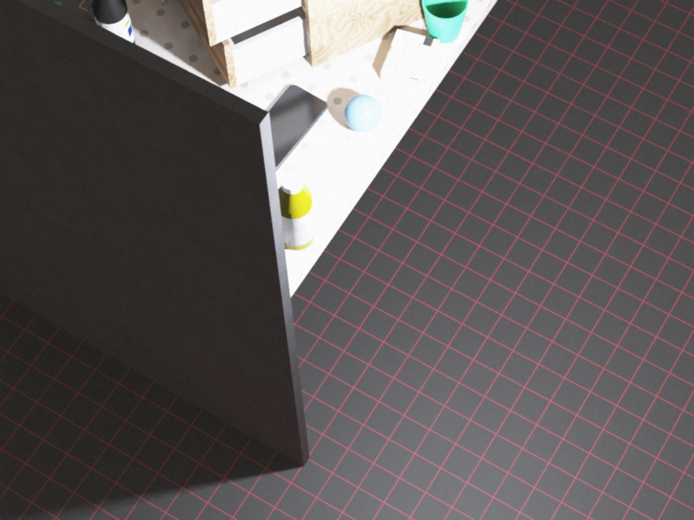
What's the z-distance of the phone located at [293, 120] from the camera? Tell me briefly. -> The distance between the lens and the phone located at [293, 120] is 2.5 m.
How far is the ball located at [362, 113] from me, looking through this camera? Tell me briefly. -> The camera sees the ball located at [362, 113] at a depth of 2.4 m.
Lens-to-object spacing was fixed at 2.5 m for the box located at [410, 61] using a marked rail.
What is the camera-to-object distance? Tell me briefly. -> The camera is separated from the box located at [410, 61] by 2.5 m.
